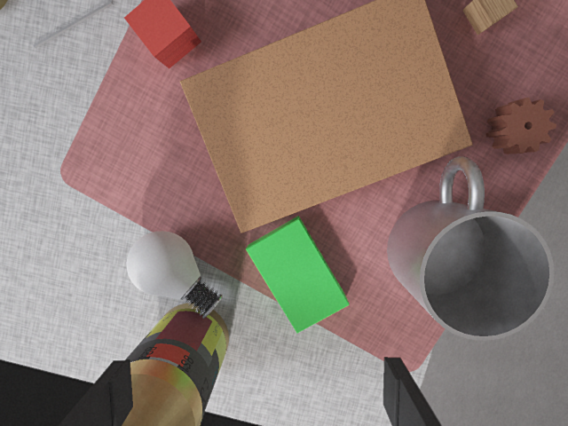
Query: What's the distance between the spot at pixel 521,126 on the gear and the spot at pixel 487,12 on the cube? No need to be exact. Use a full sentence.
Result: The 3D distance between the spot at pixel 521,126 on the gear and the spot at pixel 487,12 on the cube comes to 0.09 metres.
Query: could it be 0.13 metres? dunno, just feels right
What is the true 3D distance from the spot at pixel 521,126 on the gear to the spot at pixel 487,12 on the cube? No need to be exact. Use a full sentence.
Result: The Euclidean distance from the spot at pixel 521,126 on the gear to the spot at pixel 487,12 on the cube measures 0.09 metres.
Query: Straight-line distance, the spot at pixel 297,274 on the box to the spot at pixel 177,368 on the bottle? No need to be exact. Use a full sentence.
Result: Between the spot at pixel 297,274 on the box and the spot at pixel 177,368 on the bottle, the distance is 0.12 metres.
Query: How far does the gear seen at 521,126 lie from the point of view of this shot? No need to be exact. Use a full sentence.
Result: The z-distance from the camera to the gear seen at 521,126 is 0.31 metres.
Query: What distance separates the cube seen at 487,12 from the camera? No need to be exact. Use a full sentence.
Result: Along the camera's viewing axis, the cube seen at 487,12 is 0.3 metres out.
